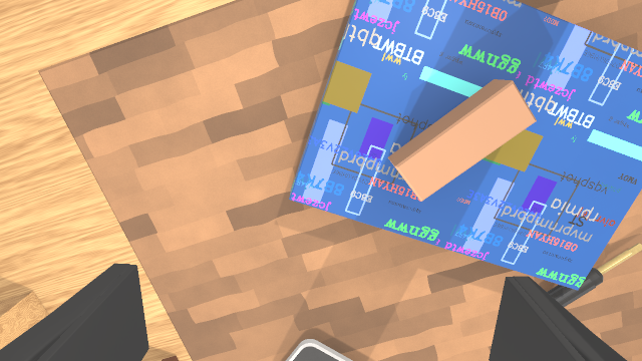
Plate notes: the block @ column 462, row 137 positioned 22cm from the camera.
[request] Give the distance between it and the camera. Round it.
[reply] 22cm
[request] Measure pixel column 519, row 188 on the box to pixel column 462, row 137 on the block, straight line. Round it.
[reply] 7cm
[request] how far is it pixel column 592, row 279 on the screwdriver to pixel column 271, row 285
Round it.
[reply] 26cm
